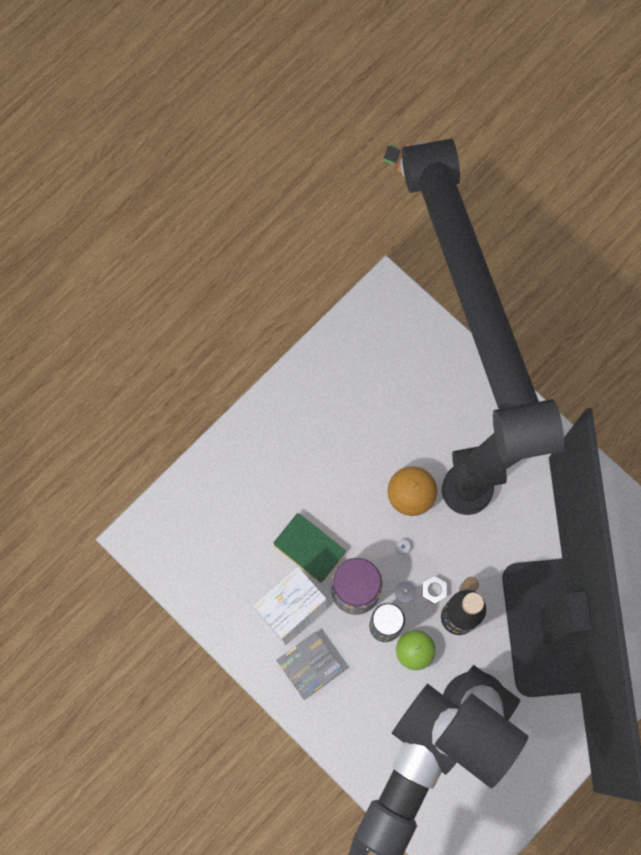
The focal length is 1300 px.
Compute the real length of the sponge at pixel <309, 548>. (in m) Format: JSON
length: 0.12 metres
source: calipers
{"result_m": 0.12}
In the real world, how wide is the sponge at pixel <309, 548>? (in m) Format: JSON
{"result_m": 0.08}
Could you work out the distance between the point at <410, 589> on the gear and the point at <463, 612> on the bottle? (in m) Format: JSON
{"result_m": 0.23}
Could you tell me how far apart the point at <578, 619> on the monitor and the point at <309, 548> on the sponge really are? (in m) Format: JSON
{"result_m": 0.56}
